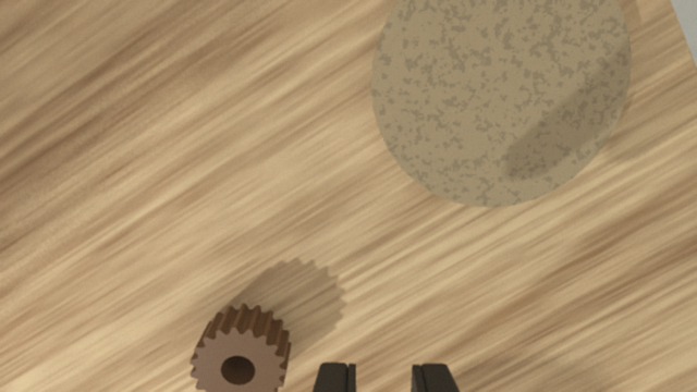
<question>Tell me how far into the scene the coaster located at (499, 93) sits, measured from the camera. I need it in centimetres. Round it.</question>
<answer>Around 17 cm.</answer>
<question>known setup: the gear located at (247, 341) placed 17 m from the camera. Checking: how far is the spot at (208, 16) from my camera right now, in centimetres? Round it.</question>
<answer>It's 16 cm away.</answer>
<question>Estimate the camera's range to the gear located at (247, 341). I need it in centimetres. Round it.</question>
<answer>17 m can't be right. It looks like about 17 cm.</answer>
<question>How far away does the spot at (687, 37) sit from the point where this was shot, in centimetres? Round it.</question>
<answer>Maybe 105 cm.</answer>
